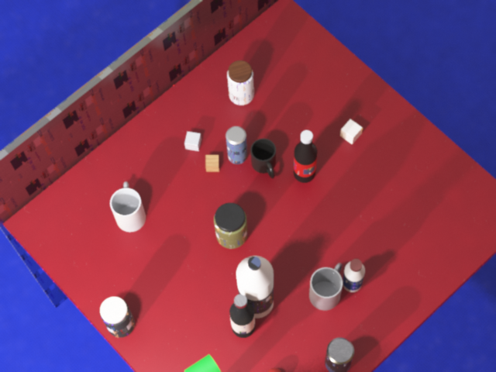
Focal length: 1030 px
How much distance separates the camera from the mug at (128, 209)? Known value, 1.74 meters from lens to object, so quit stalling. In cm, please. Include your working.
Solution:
Depth ≈ 174.0 cm (given)
There's nothing to calculate: the depth is 174.0 cm.
